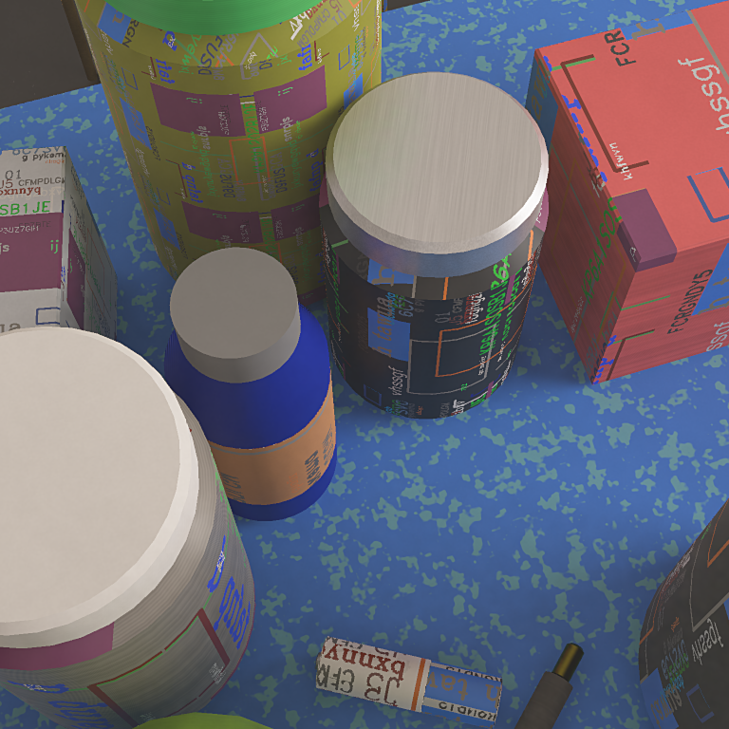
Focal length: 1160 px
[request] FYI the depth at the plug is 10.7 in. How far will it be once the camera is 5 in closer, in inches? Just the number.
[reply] 5.7
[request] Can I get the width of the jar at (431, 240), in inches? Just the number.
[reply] 1.9
